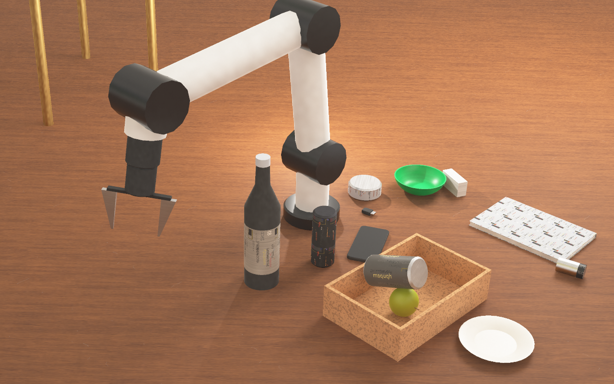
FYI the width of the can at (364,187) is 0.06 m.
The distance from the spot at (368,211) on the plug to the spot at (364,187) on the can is 0.06 m.
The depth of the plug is 1.63 m.
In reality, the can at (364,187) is 0.06 m wide.
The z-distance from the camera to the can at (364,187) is 1.67 m.
